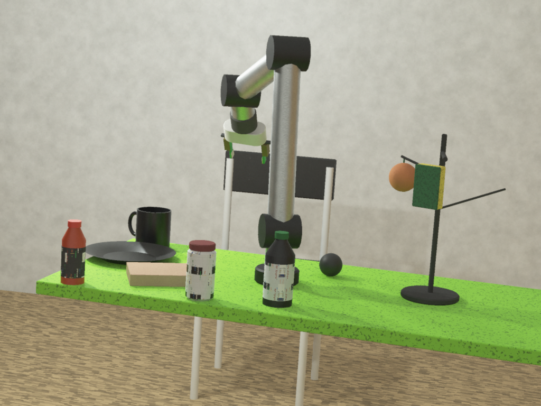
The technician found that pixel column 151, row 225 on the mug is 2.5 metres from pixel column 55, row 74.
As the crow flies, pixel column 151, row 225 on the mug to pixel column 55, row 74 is 2.5 metres.
